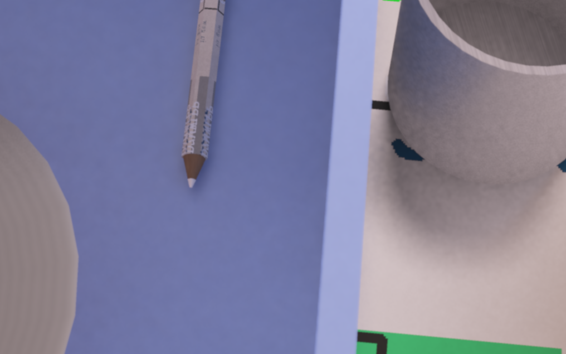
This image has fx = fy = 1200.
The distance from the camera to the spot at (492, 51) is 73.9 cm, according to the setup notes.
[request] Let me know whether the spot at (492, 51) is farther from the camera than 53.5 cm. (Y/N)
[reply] Y.
